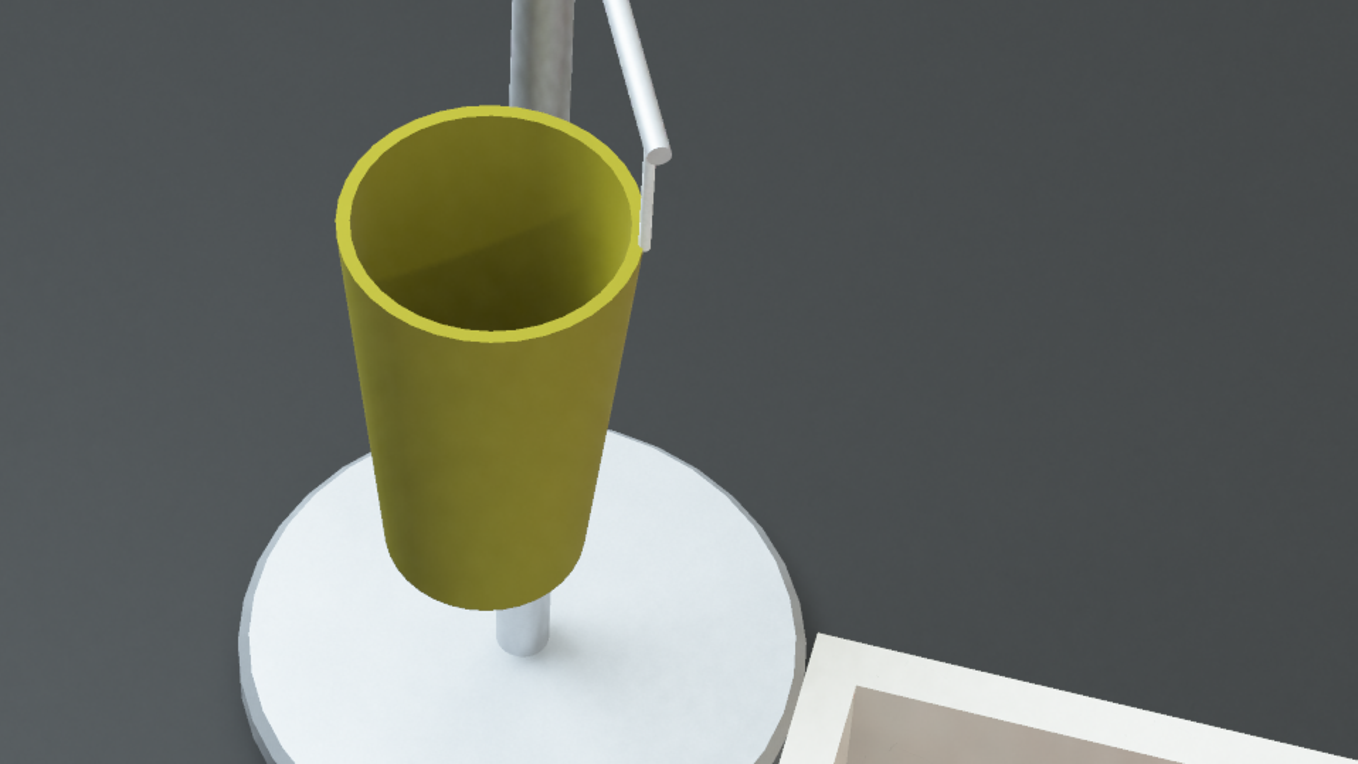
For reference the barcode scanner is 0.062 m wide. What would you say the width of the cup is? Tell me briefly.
0.057 m, roughly.
